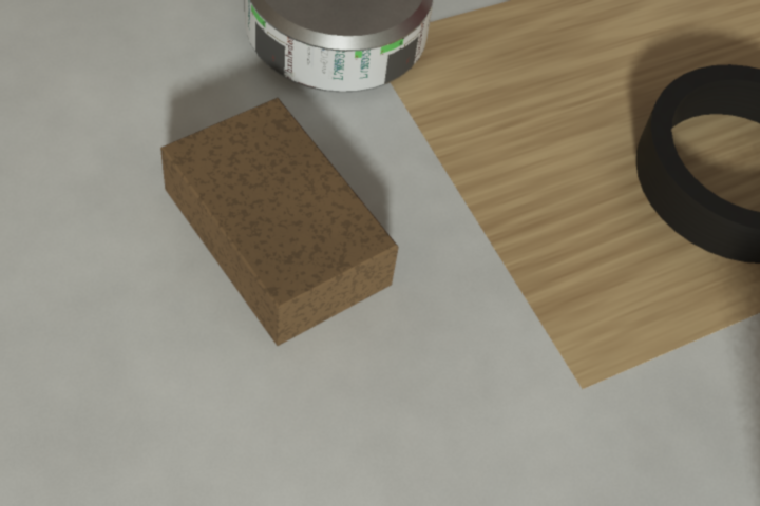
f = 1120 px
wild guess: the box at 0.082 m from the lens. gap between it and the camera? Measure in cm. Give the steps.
Actual size ≈ 5.9 cm
Endpoints: (215, 259), (338, 172)
Size in the image = √((338 − 215)² + (259 − 172)²) = 151 px
Depth = focal length × actual size / size in the image = 1120 × 5.9 / 151 = 43.8 cm
